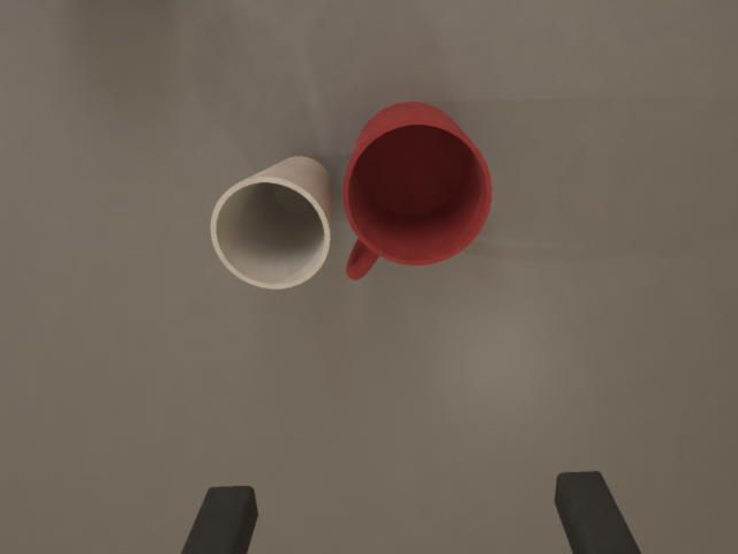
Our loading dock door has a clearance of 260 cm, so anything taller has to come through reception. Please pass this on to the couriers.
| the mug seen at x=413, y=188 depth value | 40 cm |
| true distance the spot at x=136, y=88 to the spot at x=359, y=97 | 15 cm |
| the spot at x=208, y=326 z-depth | 45 cm |
